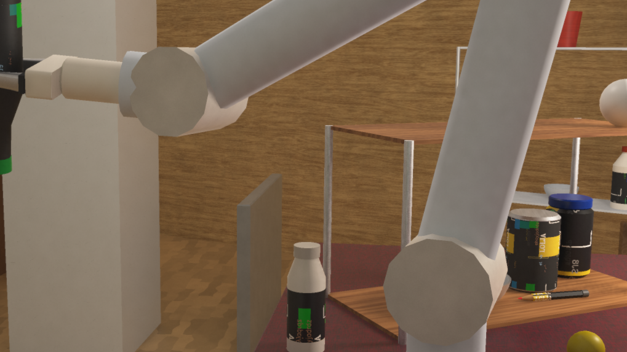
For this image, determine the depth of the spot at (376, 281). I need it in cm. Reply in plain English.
Estimated at 121.5 cm.

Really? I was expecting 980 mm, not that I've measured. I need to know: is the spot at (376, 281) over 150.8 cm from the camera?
no

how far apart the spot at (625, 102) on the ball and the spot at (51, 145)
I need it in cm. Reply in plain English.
Looks like 186.3 cm.

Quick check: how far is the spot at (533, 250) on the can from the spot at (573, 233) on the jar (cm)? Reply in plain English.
Around 11.3 cm.

